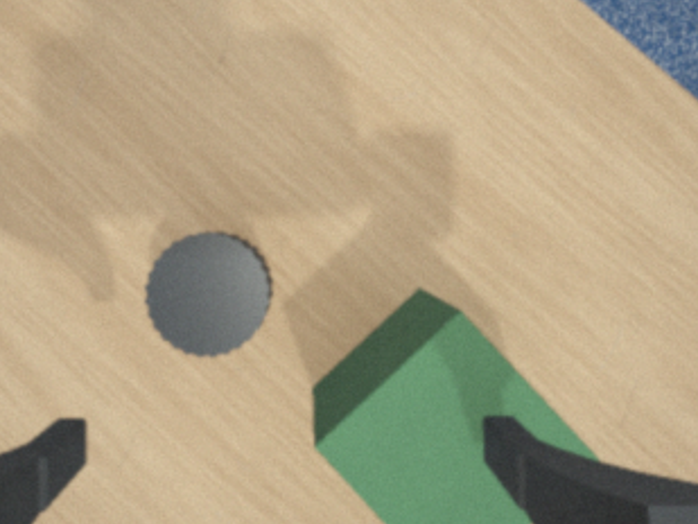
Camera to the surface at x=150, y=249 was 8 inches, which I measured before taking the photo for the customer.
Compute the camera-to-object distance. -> 8 inches
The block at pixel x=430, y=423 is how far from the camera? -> approximately 6.2 inches
